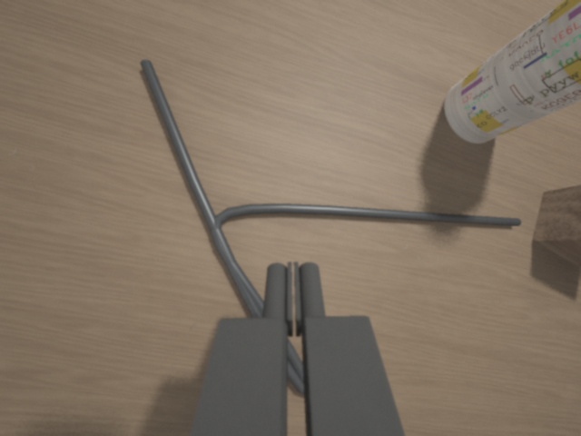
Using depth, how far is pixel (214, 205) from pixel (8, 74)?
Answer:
approximately 13.6 cm
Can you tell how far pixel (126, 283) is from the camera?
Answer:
approximately 12.9 cm
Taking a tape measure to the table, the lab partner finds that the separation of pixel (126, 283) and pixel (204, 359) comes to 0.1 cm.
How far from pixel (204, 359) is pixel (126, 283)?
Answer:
0.1 cm can't be right. It looks like about 6.2 cm.
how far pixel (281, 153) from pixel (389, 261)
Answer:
approximately 10.7 cm
